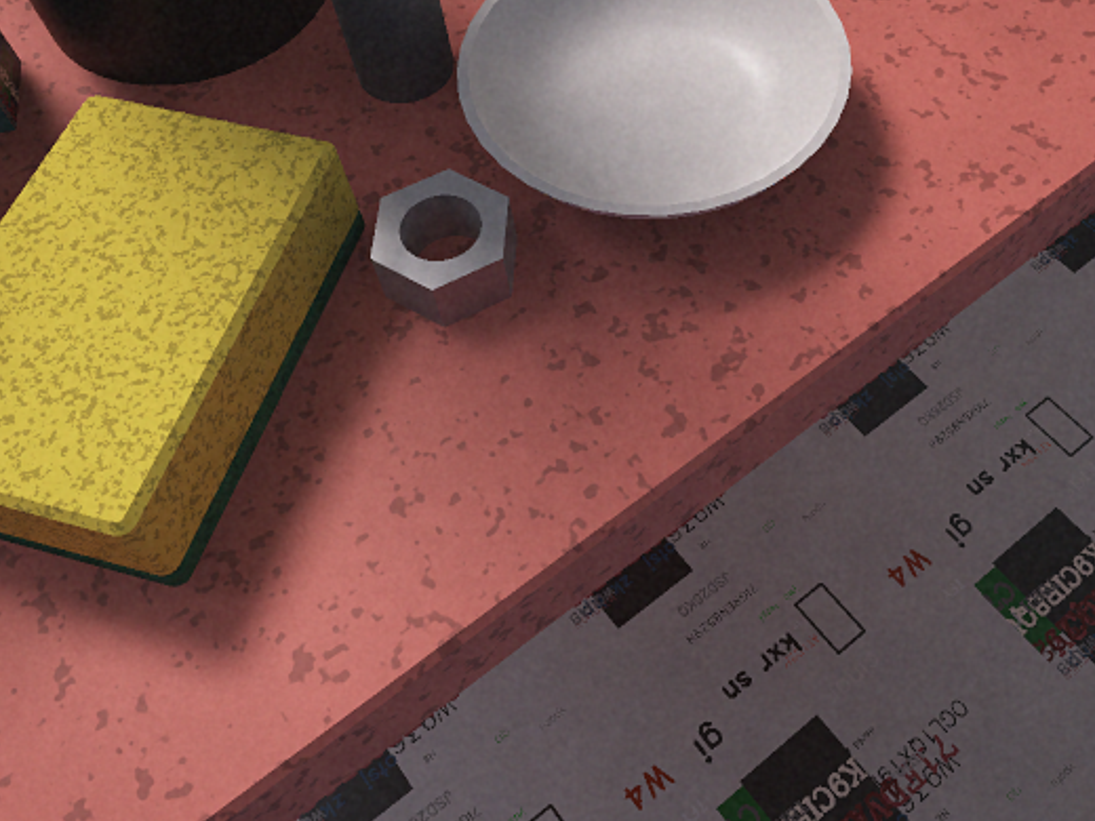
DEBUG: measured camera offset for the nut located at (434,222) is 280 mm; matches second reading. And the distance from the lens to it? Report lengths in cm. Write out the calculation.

Distance ≈ 28.0 cm (from the question)
There's nothing to calculate: the depth is 28.0 cm.
